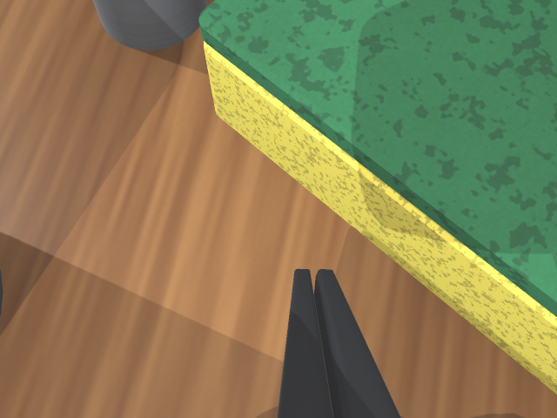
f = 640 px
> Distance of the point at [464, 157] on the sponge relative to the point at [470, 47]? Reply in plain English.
It comes to 2.2cm.
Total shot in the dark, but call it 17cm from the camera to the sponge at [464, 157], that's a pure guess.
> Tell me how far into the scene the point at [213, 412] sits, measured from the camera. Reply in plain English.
The depth is 11.9cm.
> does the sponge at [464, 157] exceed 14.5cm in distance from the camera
No
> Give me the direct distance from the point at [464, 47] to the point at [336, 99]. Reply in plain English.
Estimated: 2.5cm.
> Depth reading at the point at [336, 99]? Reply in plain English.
Roughly 10.7cm.
